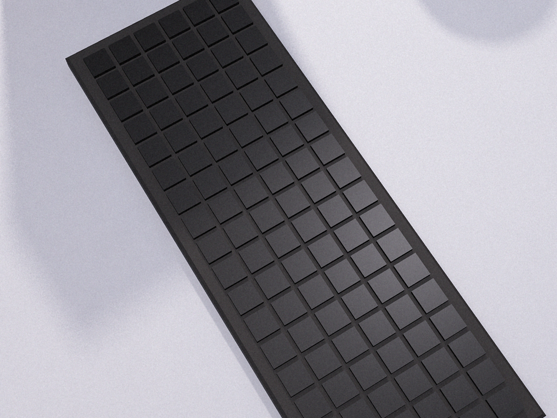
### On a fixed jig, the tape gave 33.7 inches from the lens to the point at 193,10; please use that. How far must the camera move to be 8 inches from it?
That would be 25.7 inches.

